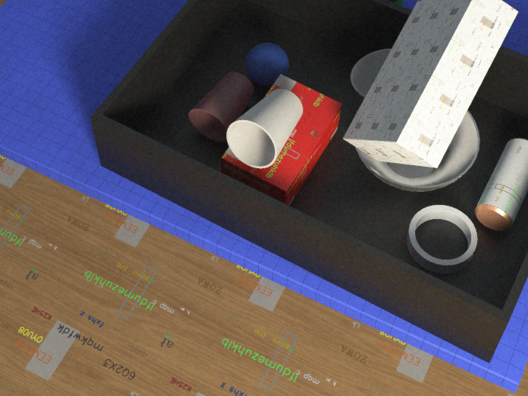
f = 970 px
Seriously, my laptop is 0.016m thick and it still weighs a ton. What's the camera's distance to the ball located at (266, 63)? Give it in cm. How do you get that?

True size ≈ 6.6 cm
Edge pixels: (249, 76), (284, 50)
Apparent size = √((284 - 249)² + (76 - 50)²) = 44 px
Distance from the camera = focal length × true size / apparent size = 970 × 6.6 / 44 = 145.5 cm
